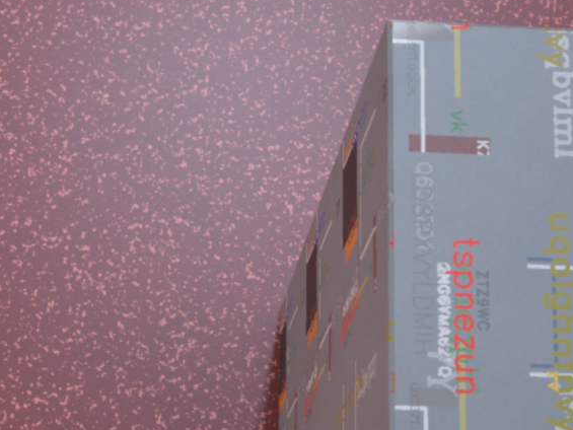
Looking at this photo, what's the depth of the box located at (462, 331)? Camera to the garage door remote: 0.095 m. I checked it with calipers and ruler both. 0.35 m.
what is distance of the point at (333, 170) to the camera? 0.435 m.
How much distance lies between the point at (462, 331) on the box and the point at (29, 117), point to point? 0.216 m.
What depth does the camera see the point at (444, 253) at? 0.354 m.
